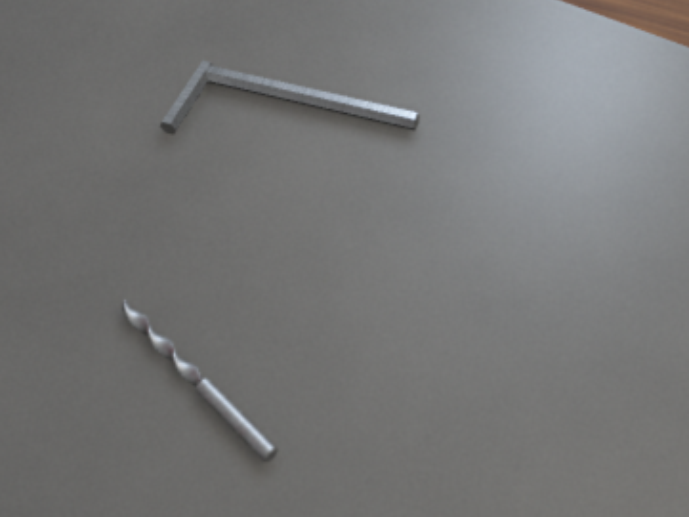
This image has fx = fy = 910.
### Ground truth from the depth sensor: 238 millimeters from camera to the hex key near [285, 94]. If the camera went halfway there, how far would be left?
119 millimeters

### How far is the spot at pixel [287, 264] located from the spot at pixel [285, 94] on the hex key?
52 millimeters

